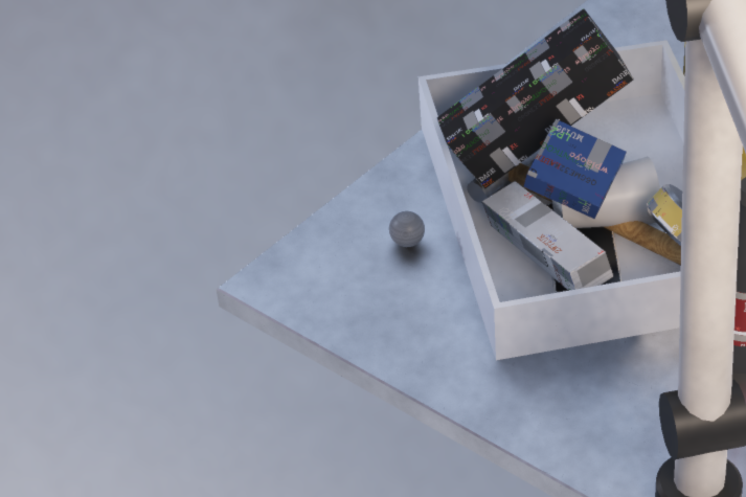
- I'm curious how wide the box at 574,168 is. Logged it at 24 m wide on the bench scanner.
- It looks closer to 0.09 m, so I'd double-check that 24 m.
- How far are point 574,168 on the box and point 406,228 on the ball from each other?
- Estimated: 0.2 m.
